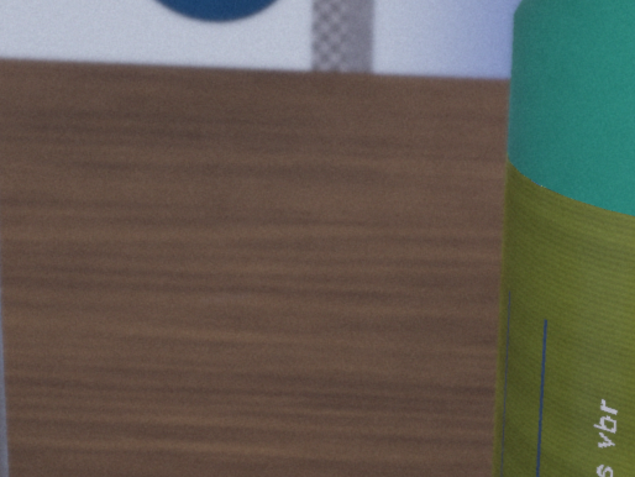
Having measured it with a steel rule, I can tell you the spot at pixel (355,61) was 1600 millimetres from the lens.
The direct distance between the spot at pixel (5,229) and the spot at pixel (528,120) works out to 311 millimetres.
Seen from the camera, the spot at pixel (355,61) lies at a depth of 1600 millimetres.
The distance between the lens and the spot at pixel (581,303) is 164 millimetres.
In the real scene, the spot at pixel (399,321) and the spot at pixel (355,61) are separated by 1223 millimetres, point to point.
